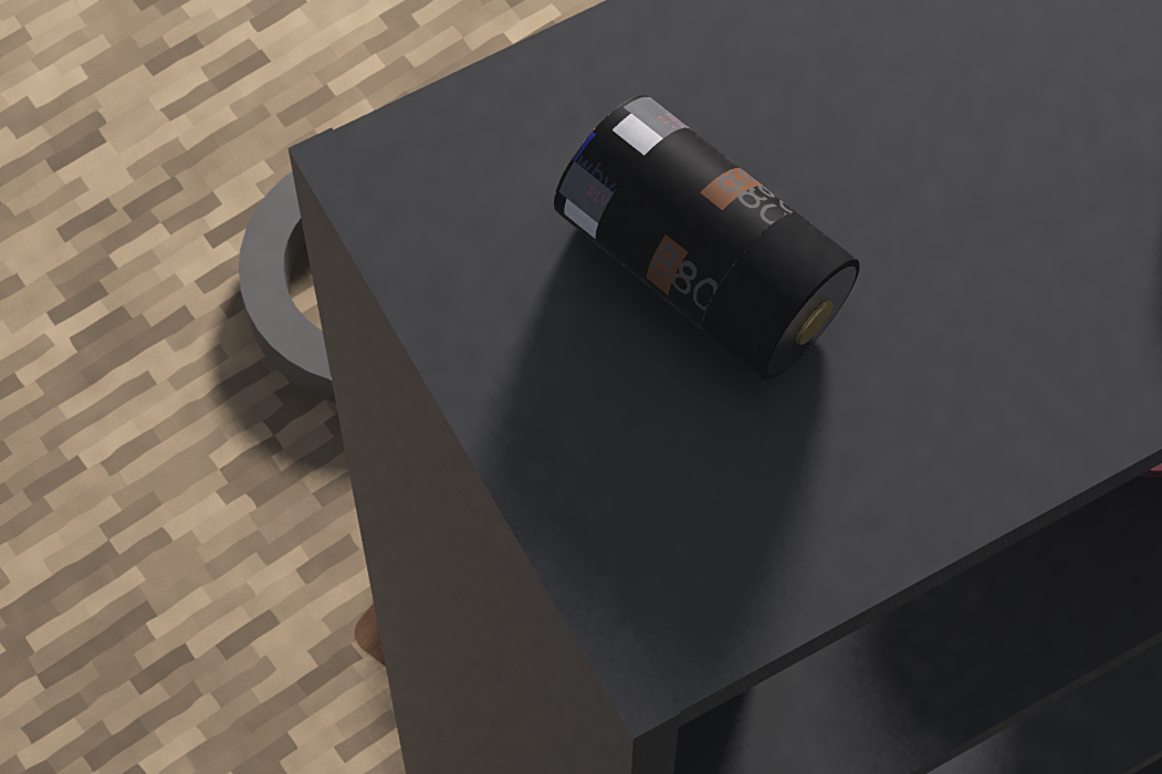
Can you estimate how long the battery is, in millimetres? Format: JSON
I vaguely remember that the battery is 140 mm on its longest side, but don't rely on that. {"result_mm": 66}
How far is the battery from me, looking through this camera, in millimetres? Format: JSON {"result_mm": 614}
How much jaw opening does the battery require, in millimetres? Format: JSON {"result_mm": 32}
